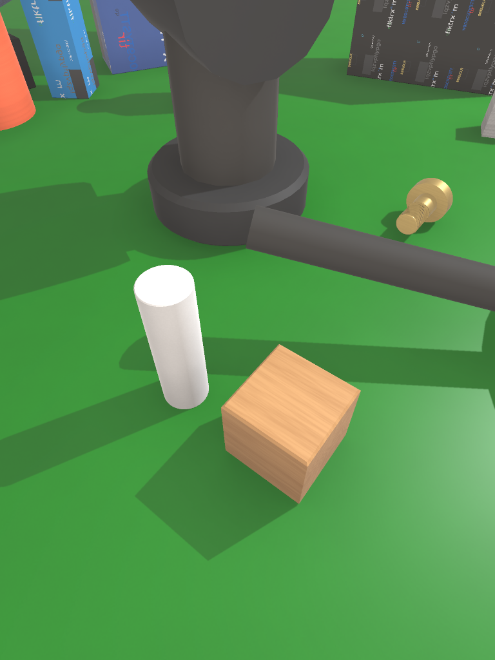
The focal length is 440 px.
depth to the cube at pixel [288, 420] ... 17.5 centimeters
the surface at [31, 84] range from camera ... 49.7 centimeters
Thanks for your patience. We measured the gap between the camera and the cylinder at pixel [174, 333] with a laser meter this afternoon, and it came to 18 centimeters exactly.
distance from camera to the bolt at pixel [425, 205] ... 30.4 centimeters
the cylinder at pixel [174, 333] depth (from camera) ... 18 centimeters
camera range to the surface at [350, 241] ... 21.1 centimeters
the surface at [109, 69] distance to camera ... 53.6 centimeters
